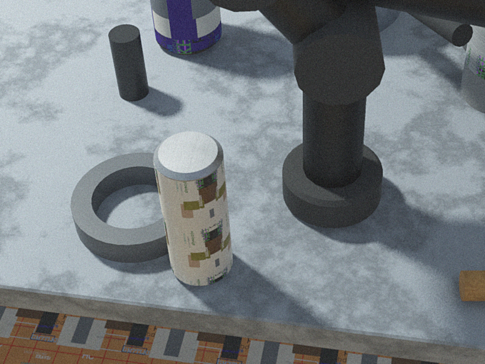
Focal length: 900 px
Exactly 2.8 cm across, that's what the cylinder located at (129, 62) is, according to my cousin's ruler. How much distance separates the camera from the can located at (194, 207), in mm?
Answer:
620mm
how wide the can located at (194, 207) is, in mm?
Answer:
48mm
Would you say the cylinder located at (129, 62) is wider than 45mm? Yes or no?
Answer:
No
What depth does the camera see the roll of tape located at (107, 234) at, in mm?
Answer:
700mm
